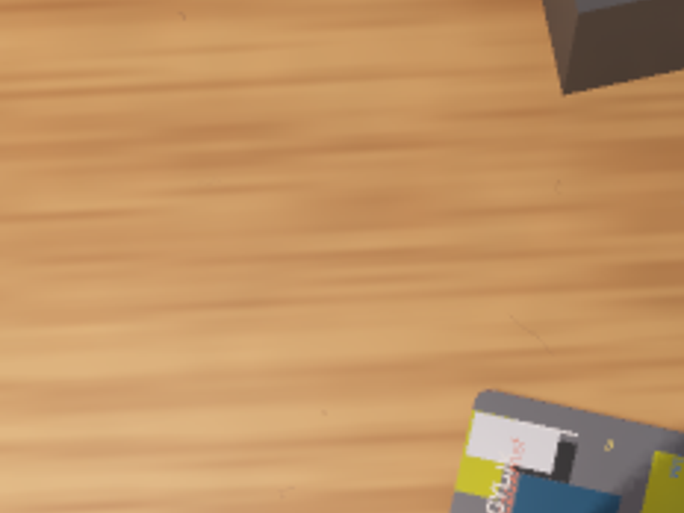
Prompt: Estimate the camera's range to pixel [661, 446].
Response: Somewhere near 185 mm.

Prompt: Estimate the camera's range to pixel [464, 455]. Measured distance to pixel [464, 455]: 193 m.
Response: Roughly 193 mm. The 193 m figure must have the wrong number or unit.

